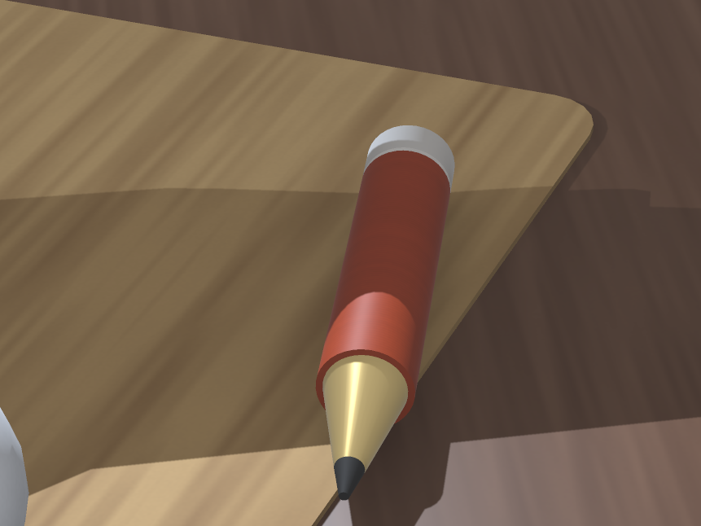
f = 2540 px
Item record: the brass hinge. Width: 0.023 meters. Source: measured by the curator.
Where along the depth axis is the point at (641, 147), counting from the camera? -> 0.479 meters
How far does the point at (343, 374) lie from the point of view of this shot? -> 0.401 meters
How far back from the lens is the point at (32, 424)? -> 0.418 meters
